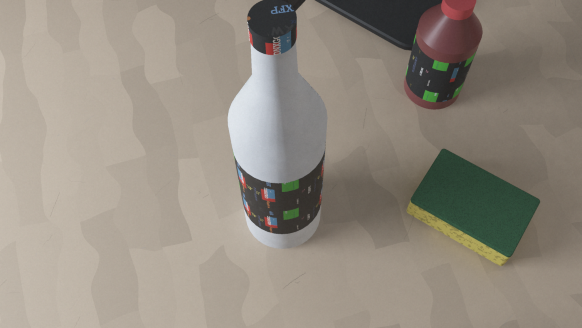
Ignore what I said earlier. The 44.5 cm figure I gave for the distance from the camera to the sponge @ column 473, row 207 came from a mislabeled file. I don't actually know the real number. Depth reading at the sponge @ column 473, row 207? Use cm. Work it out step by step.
Physical size ≈ 10.6 cm
Endpoints: (424, 177), (522, 234)
Apparent size = √((522 - 424)² + (234 - 177)²) = 113 px
Focal length ≈ 640 px
Distance from the camera = focal length × physical size / apparent size = 640 × 10.6 / 113 = 60.0 cm
